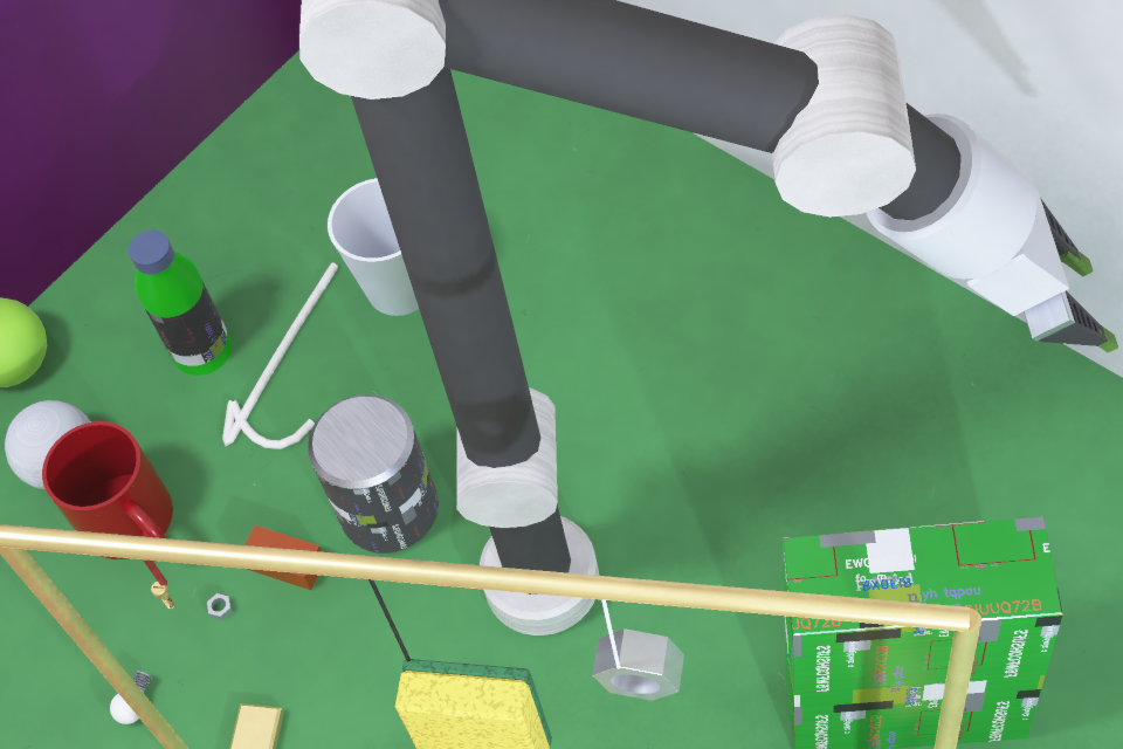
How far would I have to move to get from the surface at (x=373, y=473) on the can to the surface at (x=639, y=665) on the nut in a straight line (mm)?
About 392 millimetres
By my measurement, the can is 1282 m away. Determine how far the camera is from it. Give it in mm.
I think there's been a mix-up: it looks like 1282 millimetres, not 1282 m.
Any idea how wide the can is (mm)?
About 71 millimetres
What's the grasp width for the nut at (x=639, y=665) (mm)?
About 43 millimetres
